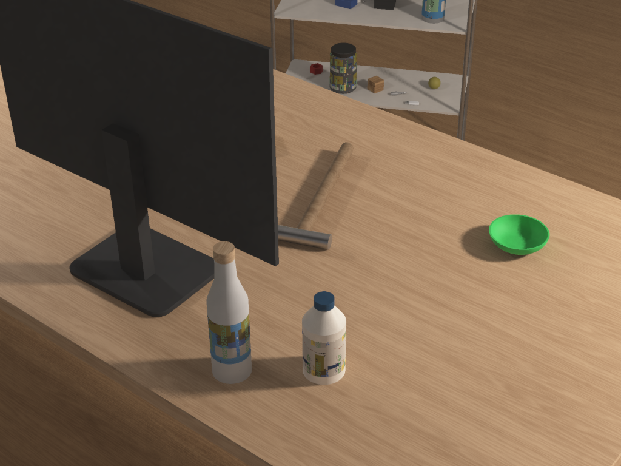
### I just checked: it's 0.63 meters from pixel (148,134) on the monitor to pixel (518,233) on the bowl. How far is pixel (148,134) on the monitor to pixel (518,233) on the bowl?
0.63 meters, going by the figure you gave.

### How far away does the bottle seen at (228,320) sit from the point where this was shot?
1.4 meters from the camera.

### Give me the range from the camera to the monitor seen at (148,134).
1.49 meters.

